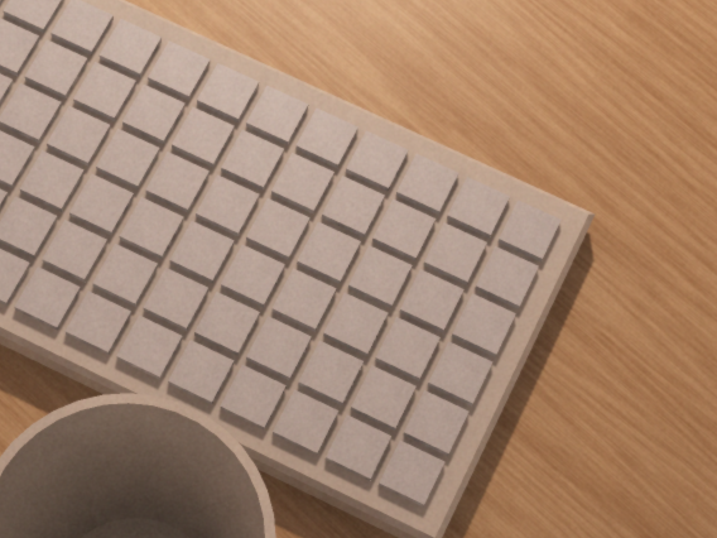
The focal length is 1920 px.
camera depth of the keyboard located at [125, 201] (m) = 0.644
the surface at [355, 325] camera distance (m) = 0.633
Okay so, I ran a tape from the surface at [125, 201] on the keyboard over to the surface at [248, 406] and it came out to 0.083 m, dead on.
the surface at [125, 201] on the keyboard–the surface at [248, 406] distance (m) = 0.083
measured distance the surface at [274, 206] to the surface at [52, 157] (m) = 0.077
